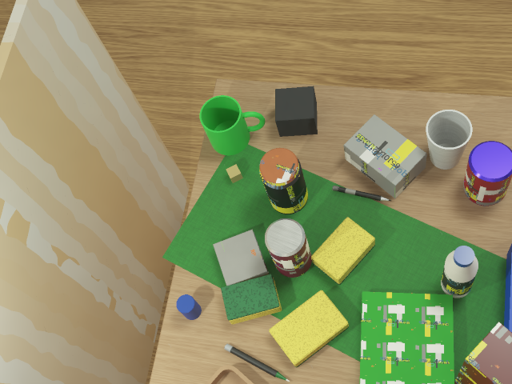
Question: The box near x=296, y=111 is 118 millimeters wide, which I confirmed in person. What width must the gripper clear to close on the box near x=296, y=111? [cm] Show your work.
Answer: Actual span = 11.8 cm (from the question)
There's nothing to calculate: the width is 11.8 cm.
